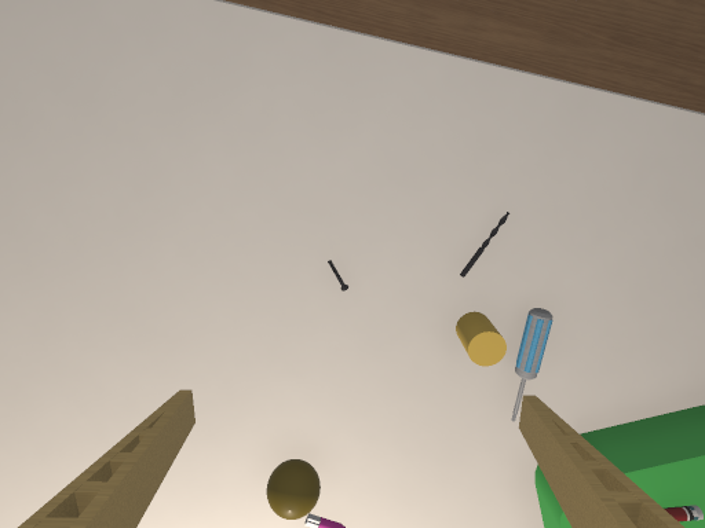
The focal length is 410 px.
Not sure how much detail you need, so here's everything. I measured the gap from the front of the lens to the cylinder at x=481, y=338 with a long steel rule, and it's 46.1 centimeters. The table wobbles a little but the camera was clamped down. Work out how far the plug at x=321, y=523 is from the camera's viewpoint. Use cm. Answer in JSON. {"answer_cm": 59.4}
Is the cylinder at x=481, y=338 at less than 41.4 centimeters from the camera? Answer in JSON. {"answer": false}
